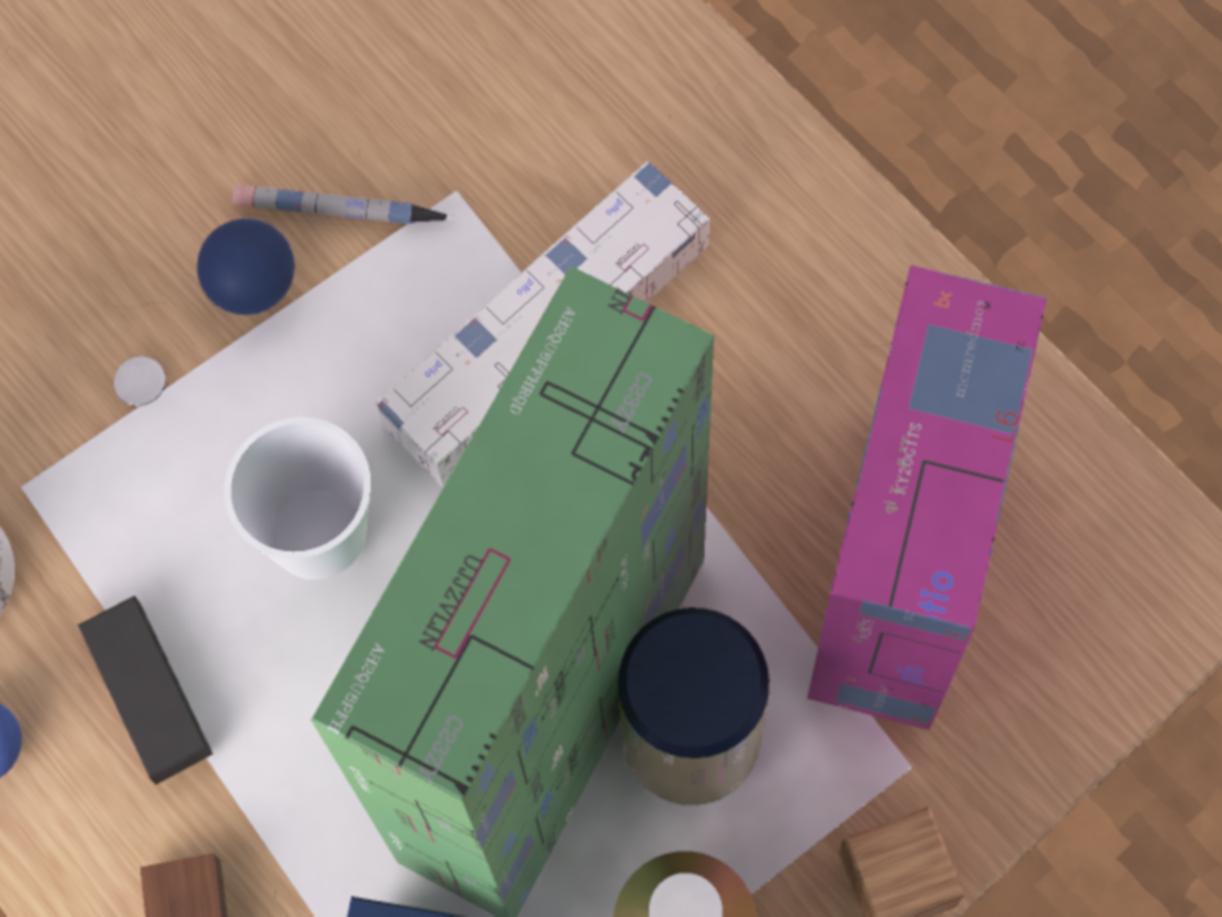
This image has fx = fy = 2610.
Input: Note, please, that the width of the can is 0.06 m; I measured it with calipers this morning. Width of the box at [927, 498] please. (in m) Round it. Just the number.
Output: 0.06
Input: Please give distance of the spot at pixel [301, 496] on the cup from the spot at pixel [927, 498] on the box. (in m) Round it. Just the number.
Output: 0.34
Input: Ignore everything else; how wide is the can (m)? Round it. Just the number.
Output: 0.06
